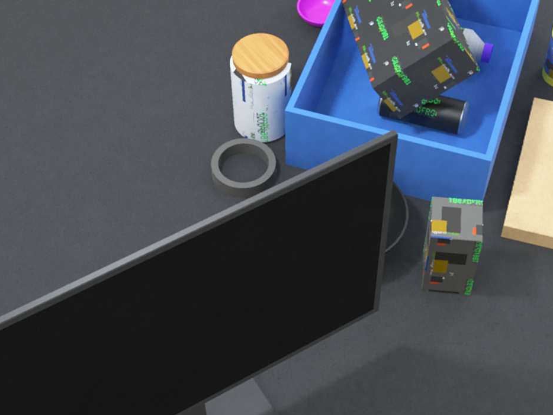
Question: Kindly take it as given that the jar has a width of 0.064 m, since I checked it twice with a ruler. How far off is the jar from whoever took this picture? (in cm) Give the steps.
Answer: True span: about 6.4 cm (from the question)
Edge pixels: (232, 87), (291, 87)
Span in the image = 291 - 232 = 59 px
Focal length: about 1090 px
Distance from the camera = focal length * true span / span in the image = 1090 * 6.4 / 59 = 118.2 cm
